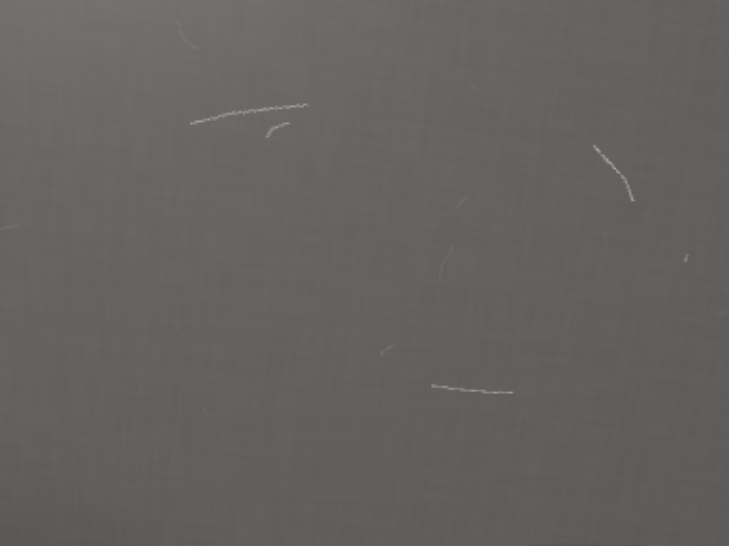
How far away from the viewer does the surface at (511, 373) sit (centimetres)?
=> 19.2 centimetres
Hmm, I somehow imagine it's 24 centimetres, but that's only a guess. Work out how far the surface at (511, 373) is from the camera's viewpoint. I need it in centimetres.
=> 19.2 centimetres
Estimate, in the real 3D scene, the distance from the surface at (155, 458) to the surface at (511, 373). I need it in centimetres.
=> 7.7 centimetres
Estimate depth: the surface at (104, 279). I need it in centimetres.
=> 18.2 centimetres
